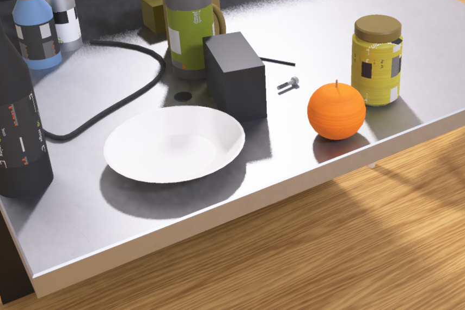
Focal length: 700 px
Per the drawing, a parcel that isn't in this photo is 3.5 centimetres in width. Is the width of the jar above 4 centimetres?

Yep.

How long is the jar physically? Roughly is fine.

12 centimetres.

